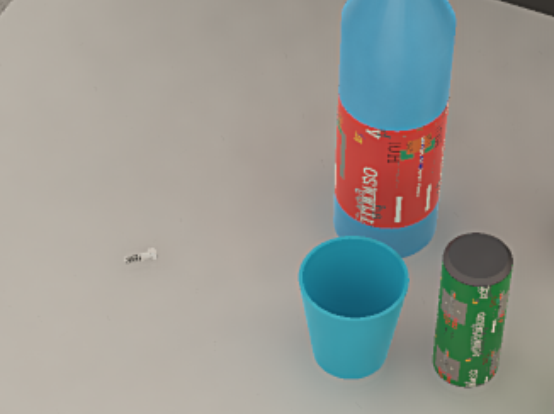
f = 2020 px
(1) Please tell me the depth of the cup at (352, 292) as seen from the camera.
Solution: About 1.61 m from the camera.
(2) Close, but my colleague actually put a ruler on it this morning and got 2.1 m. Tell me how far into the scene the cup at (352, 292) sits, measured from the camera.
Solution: Depth: 2.1 m.
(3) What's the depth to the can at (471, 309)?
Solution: The depth is 1.97 m.
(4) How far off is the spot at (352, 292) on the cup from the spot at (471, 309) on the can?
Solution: It comes to 0.17 m.
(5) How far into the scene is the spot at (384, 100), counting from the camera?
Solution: The depth is 2.01 m.
